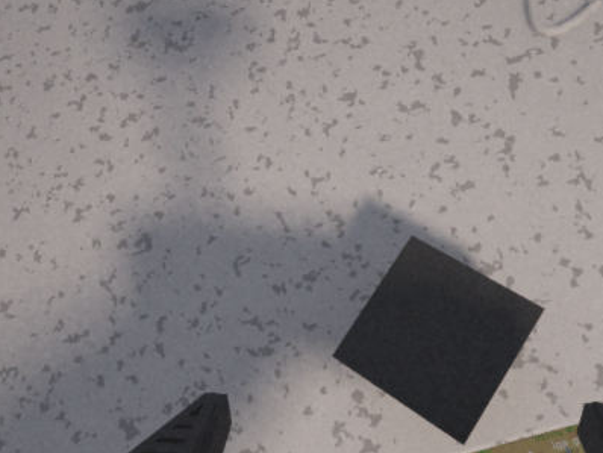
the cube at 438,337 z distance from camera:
20cm
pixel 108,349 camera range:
31cm
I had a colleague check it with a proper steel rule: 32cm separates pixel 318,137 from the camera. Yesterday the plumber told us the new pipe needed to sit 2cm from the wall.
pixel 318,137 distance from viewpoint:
32cm
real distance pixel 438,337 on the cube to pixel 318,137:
16cm
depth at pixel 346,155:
31cm
